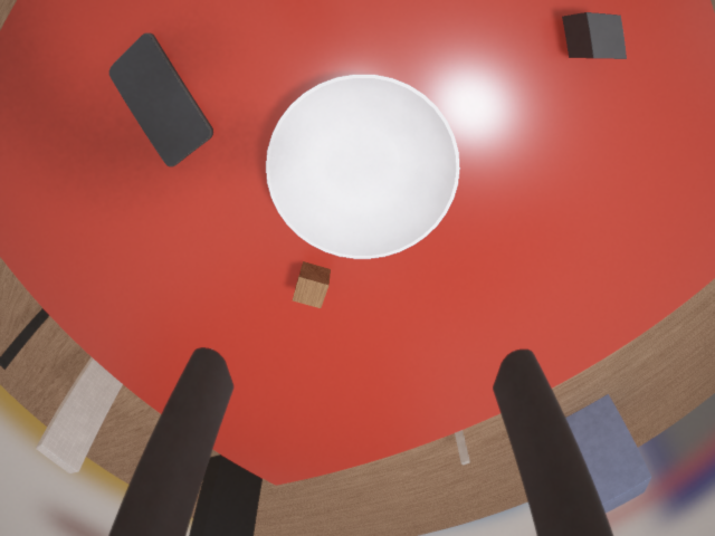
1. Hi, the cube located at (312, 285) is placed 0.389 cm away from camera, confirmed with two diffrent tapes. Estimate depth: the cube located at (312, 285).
That 0.389 cm doesn't fit this picture. I'd estimate 0.389 m.
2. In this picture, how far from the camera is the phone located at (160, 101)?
0.299 m
